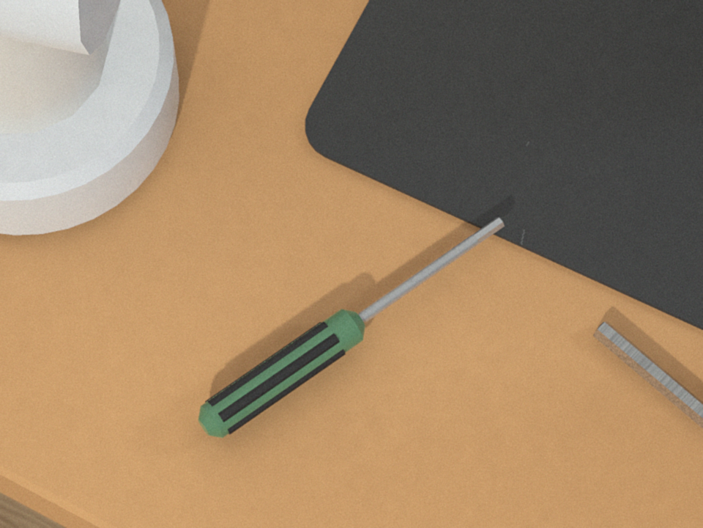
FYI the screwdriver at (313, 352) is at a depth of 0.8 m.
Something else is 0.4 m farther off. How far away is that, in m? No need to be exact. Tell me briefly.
It works out to 1.2 m.
